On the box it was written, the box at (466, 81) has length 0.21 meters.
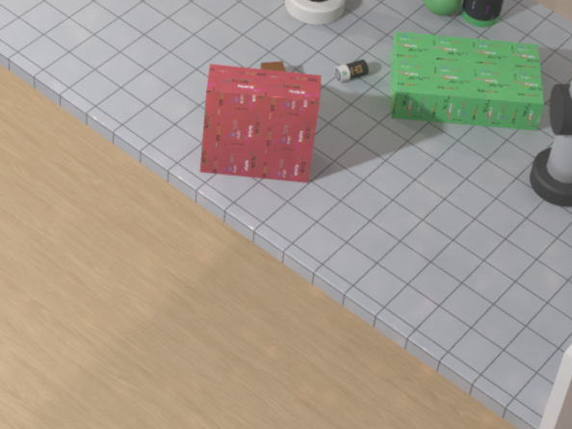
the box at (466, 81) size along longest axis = 0.21 meters.
